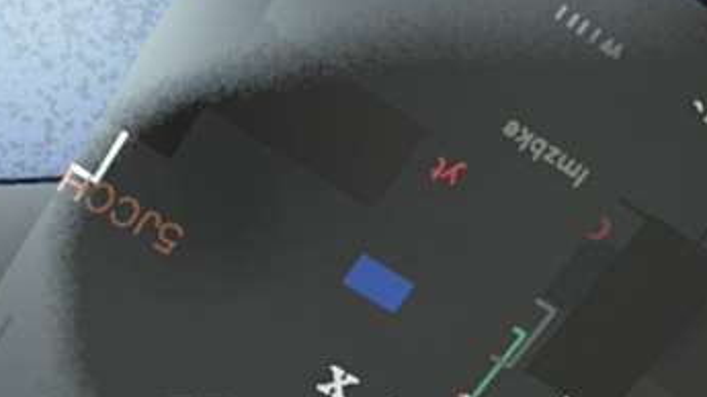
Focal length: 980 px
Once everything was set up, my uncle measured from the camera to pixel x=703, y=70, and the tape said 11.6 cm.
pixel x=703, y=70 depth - 11.6 cm
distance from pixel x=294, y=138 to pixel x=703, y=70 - 4.8 cm
